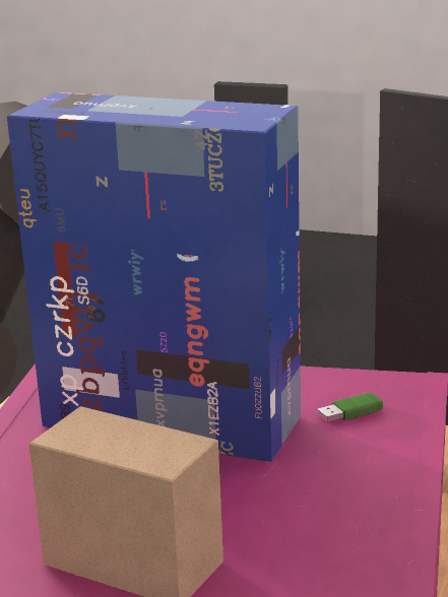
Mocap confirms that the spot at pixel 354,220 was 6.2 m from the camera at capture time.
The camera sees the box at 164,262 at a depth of 0.956 m.
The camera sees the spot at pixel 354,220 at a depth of 6.2 m.
